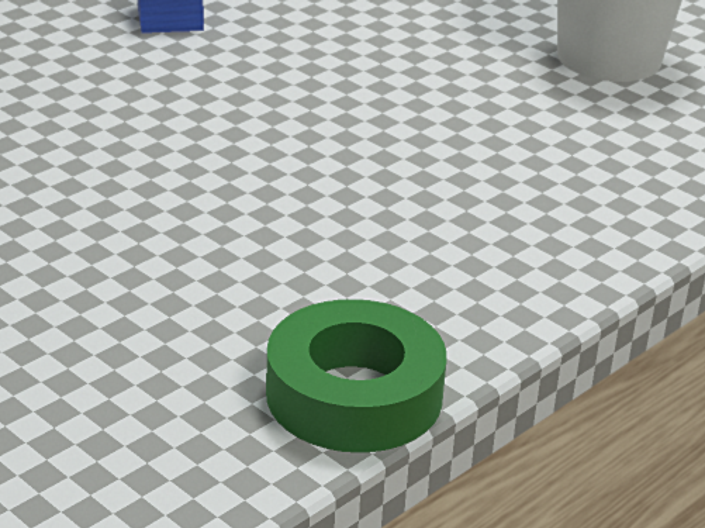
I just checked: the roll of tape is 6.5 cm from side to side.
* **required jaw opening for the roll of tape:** 6.5 cm
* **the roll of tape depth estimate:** 56.6 cm
